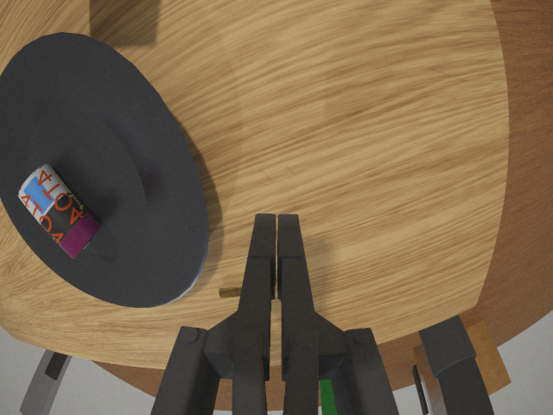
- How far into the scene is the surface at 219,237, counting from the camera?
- About 156 mm
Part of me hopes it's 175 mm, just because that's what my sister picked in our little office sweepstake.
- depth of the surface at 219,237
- About 156 mm
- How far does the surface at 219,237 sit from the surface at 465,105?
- About 172 mm
